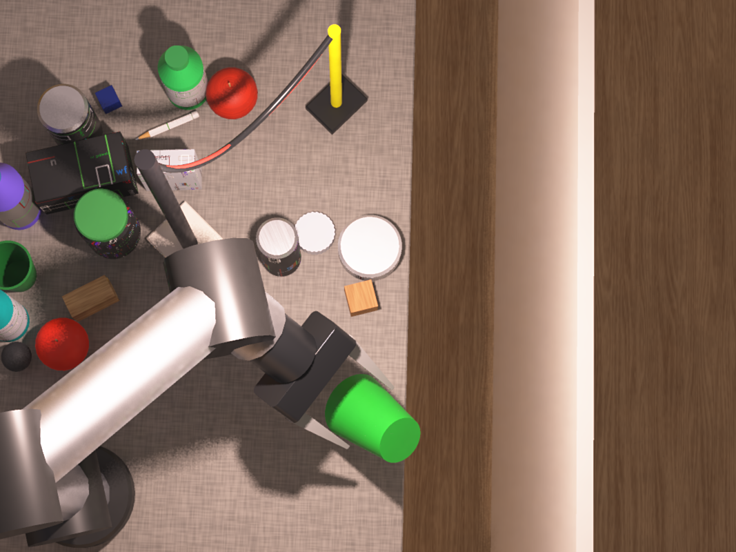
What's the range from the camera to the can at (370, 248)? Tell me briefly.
The can at (370, 248) is at a depth of 1.94 m.
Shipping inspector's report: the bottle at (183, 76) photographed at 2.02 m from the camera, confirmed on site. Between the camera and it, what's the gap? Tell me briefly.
The bottle at (183, 76) is at a depth of 2.02 m.
